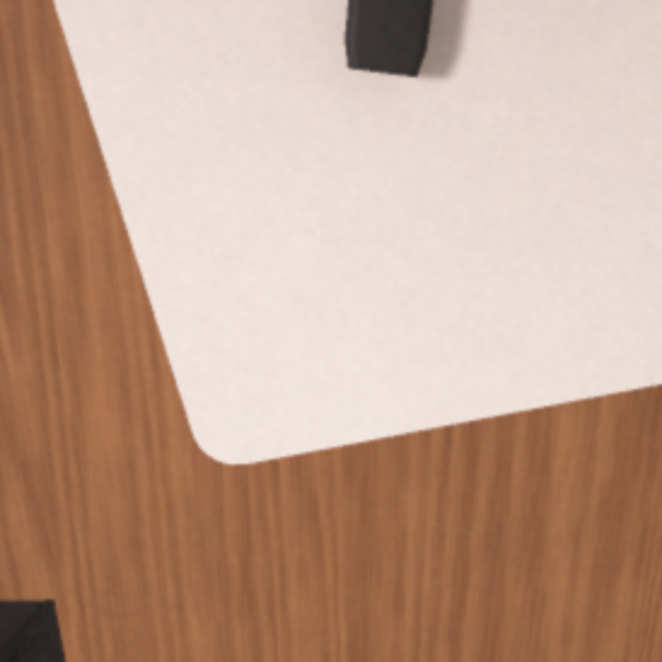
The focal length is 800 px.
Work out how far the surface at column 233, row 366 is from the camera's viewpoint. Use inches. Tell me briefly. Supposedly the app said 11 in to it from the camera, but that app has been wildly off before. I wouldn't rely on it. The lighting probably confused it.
8.6 in, roughly.
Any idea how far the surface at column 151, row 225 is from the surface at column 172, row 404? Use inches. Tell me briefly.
Estimated: 1.9 in.
